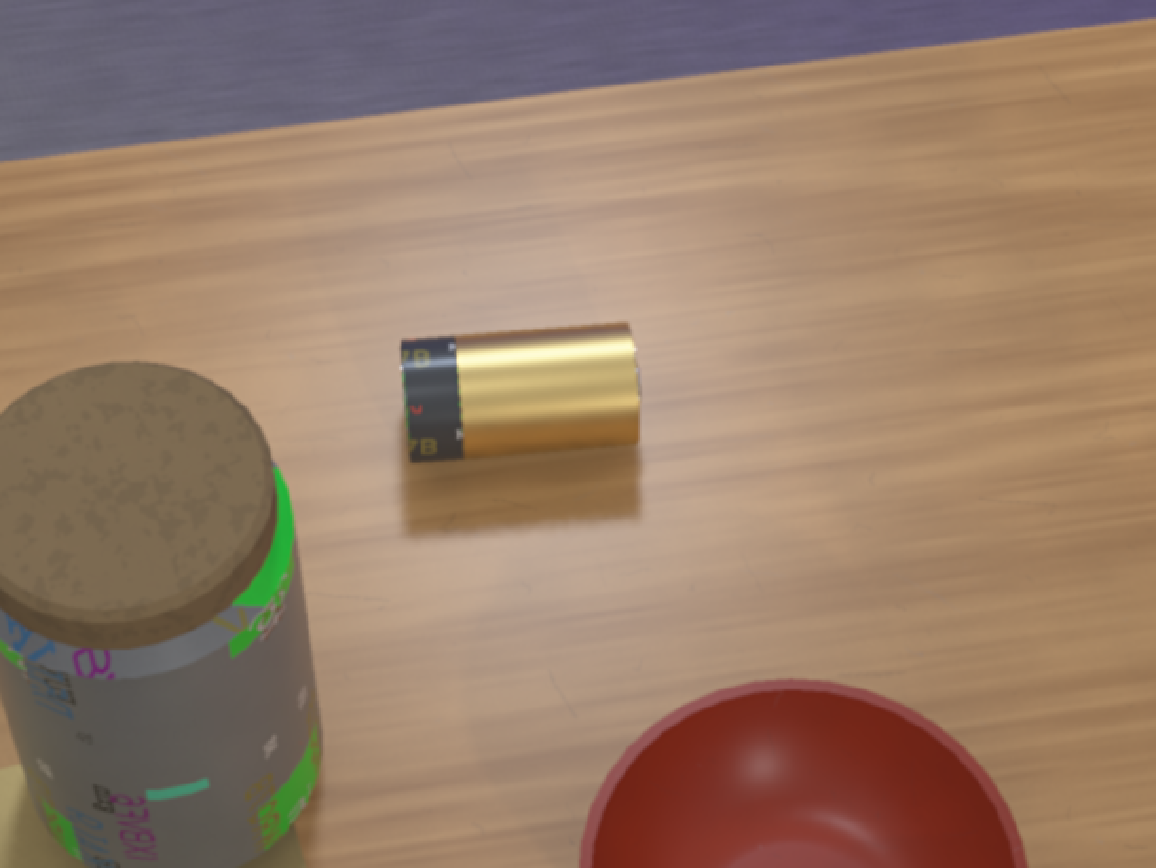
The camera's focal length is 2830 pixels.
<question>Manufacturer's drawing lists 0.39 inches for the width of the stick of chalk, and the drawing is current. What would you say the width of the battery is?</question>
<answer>around 1.3 inches</answer>
